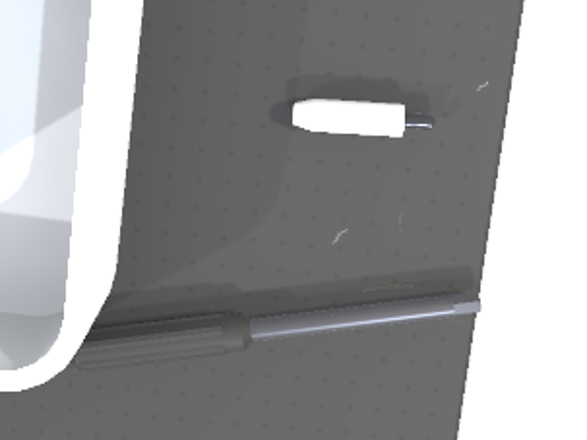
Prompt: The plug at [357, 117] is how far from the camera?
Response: 12.6 inches

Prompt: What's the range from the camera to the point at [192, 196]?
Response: 13.4 inches

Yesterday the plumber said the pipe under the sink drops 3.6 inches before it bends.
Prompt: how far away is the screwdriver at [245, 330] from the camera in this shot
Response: 13.5 inches

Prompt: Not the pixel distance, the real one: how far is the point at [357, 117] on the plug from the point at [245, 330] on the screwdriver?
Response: 3.5 inches

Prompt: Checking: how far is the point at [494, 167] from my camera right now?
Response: 13.2 inches

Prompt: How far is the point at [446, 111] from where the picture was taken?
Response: 13 inches

